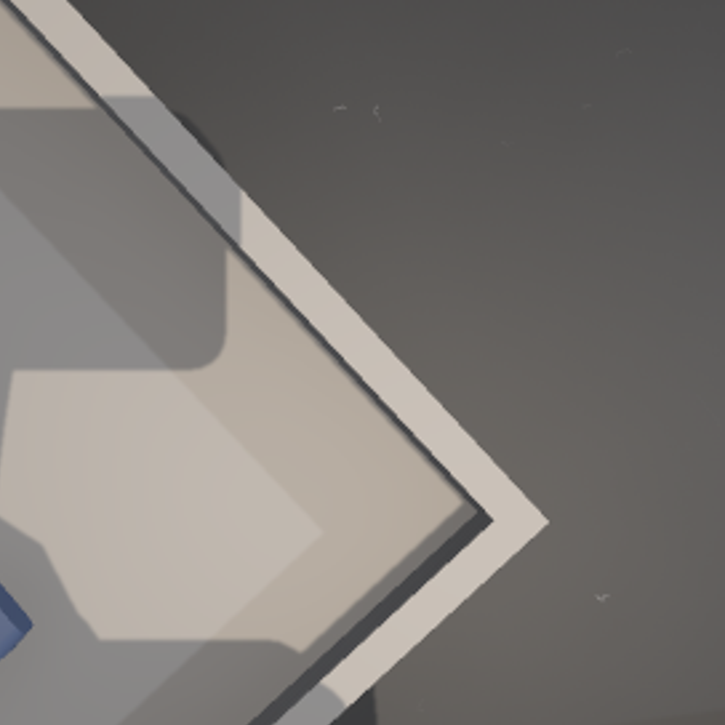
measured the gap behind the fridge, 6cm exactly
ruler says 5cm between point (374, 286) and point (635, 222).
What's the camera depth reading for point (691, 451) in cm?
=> 19
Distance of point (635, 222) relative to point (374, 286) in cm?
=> 5
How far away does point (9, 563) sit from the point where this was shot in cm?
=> 18
